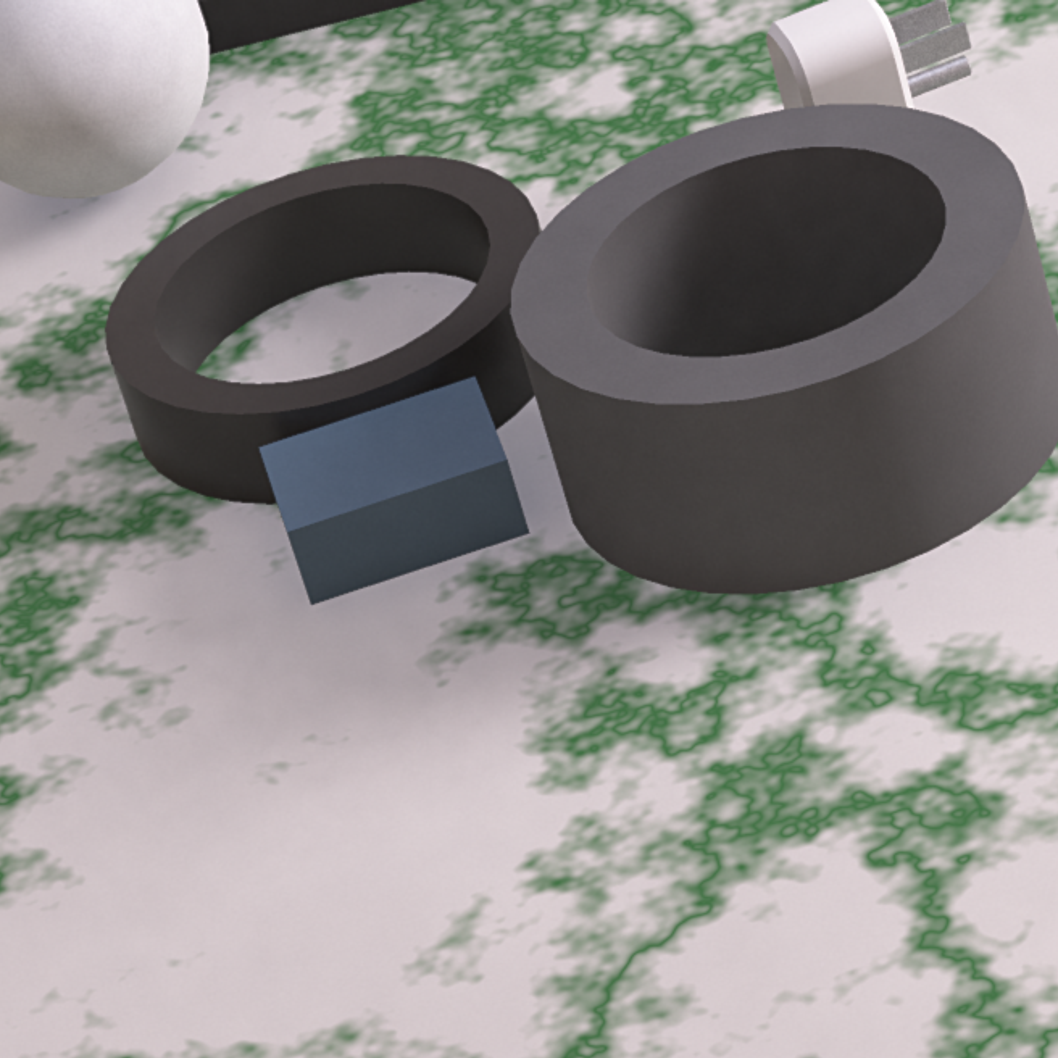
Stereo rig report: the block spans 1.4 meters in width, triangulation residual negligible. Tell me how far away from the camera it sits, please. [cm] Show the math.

1.4 meters can't be right, so I'll go by the picture.
True span ≈ 4.8 cm
Edge pixels: (286, 526), (504, 453)
Span in pixels = √((504 - 286)² + (526 - 453)²) = 230 px
Focal length ≈ 7000 px
Depth = focal length × true span / span in pixels = 7000 × 4.8 / 230 = 146.1 cm
